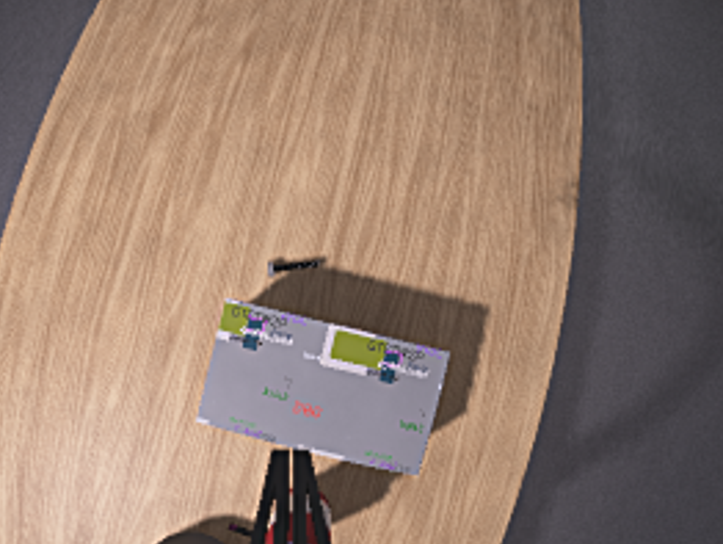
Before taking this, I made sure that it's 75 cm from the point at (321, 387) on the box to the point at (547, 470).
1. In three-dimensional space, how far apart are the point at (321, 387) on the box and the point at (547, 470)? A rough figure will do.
75 cm
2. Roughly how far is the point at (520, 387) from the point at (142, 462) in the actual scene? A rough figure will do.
about 29 cm
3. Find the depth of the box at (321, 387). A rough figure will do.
about 26 cm
